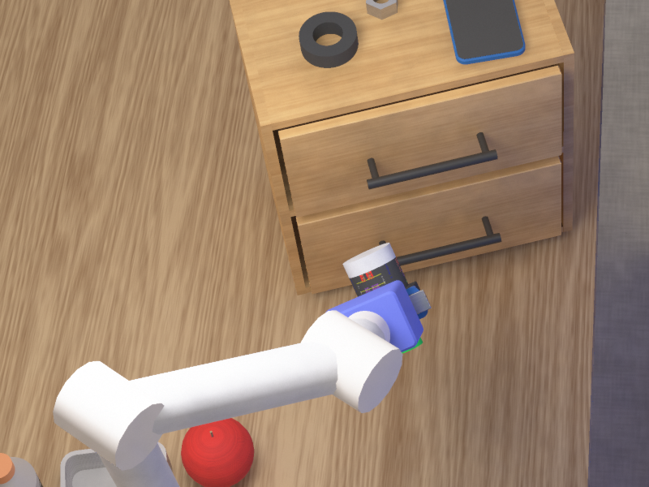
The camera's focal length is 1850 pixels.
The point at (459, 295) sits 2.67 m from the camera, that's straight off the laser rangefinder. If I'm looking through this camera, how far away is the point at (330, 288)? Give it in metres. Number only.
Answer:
2.68
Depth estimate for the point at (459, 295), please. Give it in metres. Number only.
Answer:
2.67
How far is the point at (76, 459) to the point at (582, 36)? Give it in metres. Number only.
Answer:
1.04
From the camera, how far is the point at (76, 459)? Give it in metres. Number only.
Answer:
2.54
